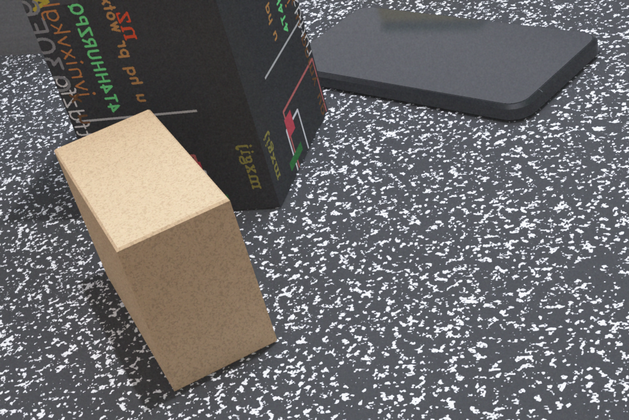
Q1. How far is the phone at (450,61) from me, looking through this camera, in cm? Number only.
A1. 51.3

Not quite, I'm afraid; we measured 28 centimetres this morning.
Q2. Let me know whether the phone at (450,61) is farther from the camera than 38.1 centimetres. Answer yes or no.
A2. no

